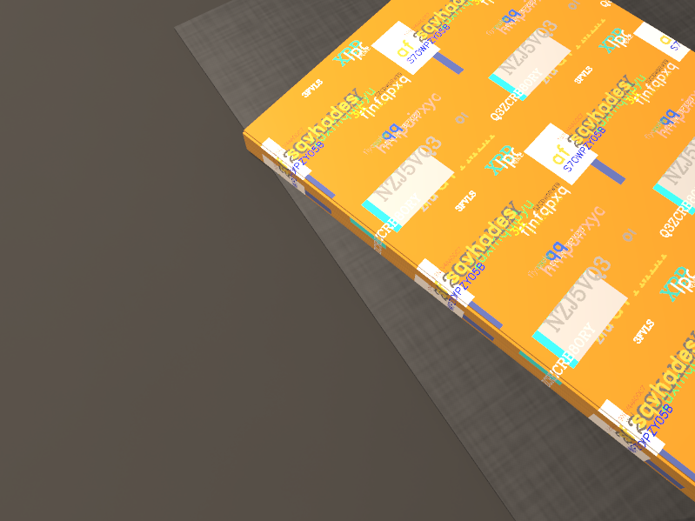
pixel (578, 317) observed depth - 25.6 centimetres.
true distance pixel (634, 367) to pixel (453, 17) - 17.1 centimetres.
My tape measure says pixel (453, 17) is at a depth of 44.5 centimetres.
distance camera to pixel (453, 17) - 44.5 centimetres.
